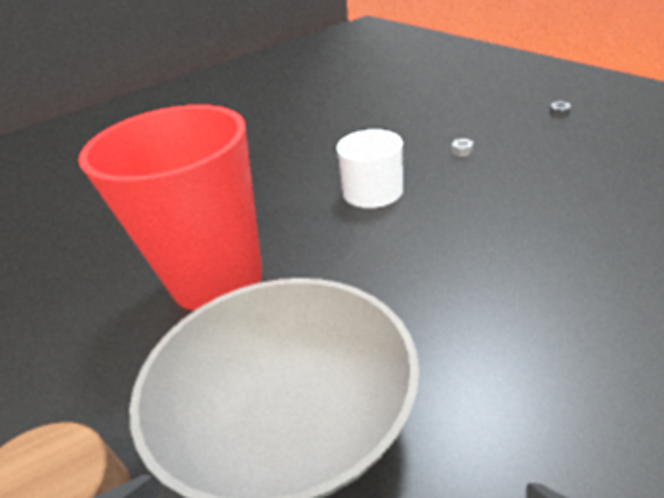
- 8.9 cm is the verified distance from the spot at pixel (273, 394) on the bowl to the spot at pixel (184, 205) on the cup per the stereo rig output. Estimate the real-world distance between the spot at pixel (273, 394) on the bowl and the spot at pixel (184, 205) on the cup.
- 8.9 cm
